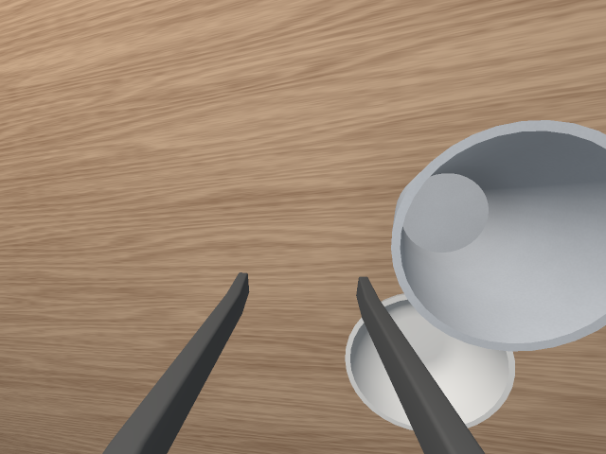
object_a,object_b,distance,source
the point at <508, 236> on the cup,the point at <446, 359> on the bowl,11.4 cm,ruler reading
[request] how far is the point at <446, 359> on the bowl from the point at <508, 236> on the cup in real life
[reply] 11.4 cm.
